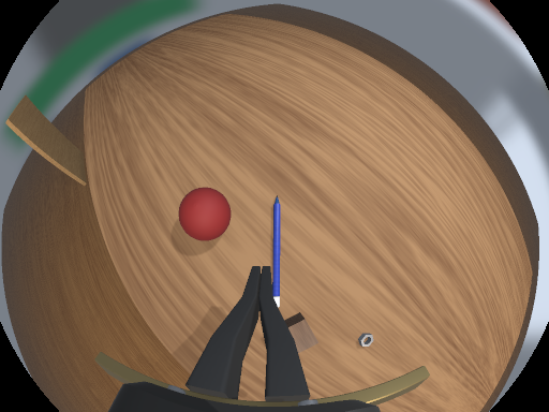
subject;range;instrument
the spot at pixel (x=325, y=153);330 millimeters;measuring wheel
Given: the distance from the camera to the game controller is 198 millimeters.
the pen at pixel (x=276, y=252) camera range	257 millimeters.
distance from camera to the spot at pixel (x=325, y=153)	330 millimeters.
